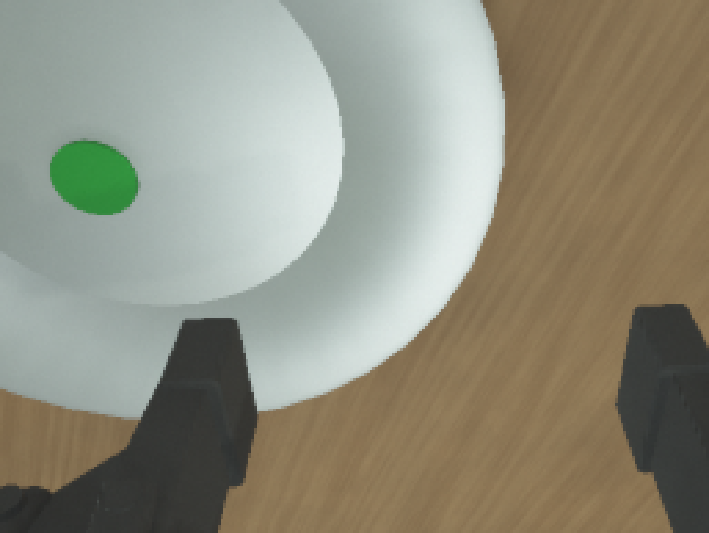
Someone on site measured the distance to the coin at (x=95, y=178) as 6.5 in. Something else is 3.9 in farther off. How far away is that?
Going by the figure you gave, it's 10.4 in.
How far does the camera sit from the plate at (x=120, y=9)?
Depth: 5.7 in.
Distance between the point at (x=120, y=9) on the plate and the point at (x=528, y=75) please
It comes to 3.3 in.
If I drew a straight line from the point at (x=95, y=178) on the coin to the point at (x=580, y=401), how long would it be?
It comes to 5.7 in.
